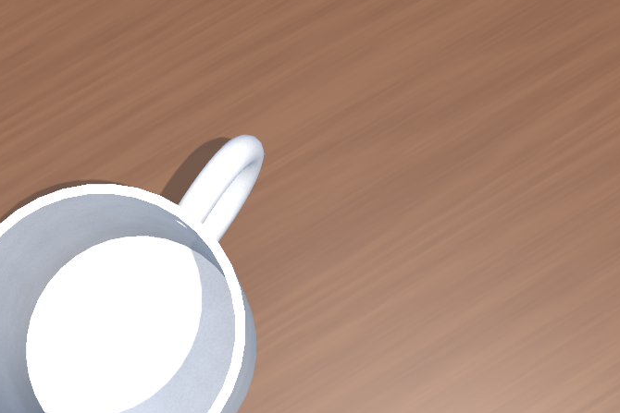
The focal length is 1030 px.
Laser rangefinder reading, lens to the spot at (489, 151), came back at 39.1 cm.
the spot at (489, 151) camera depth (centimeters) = 39.1
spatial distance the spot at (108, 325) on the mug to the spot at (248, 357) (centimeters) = 7.2
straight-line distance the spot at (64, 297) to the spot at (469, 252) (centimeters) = 15.1
